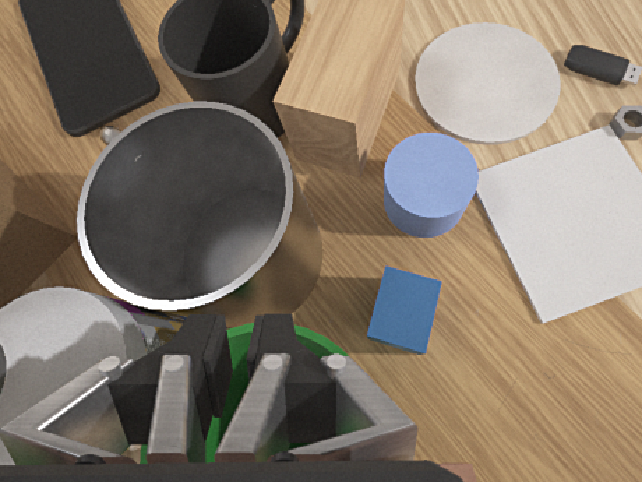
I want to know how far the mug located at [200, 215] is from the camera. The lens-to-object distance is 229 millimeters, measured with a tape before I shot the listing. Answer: I'll go with the given 229 millimeters.
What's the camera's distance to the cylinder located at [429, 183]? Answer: Depth: 189 millimeters.
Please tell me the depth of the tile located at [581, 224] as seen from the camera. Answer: That's 205 millimeters.
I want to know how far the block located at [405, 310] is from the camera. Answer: 179 millimeters.
